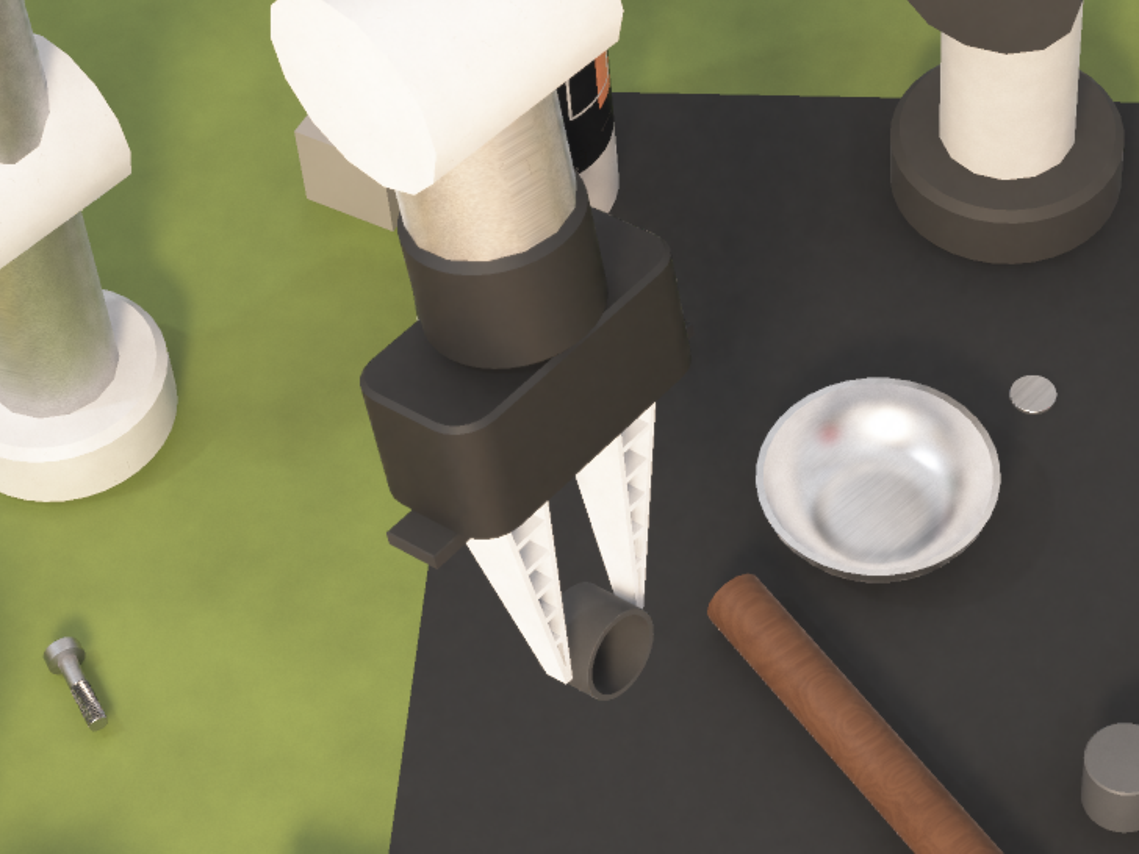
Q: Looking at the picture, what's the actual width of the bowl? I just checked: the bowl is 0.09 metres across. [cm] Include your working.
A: Real size = 9.0 cm (your figure)
There's nothing to calculate: the width is 9.0 cm.
